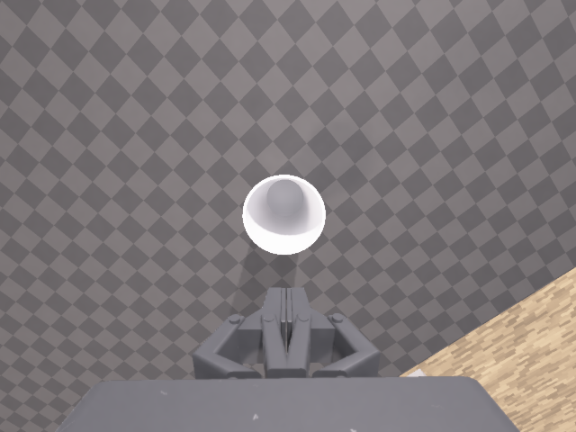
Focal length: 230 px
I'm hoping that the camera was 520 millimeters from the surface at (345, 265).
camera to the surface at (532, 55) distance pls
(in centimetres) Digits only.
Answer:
30
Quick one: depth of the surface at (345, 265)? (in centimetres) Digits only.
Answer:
38.3
